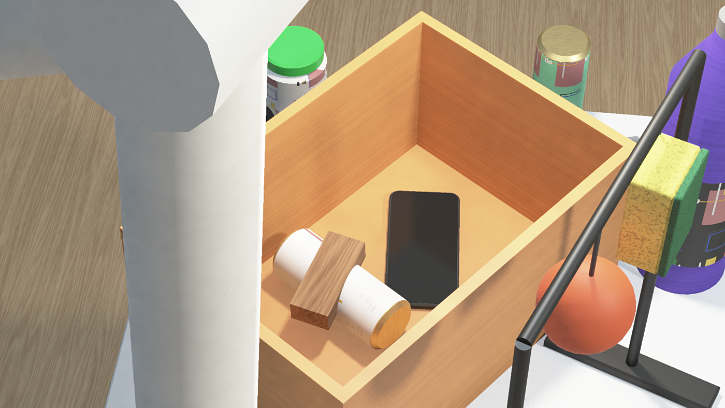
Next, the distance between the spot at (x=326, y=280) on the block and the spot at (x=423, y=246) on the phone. Roughly 12.9 cm.
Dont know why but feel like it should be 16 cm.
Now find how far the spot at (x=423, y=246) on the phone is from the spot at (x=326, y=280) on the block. Roughly 12.9 cm.
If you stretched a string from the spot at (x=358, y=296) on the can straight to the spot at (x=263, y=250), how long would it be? Somewhere around 12.6 cm.
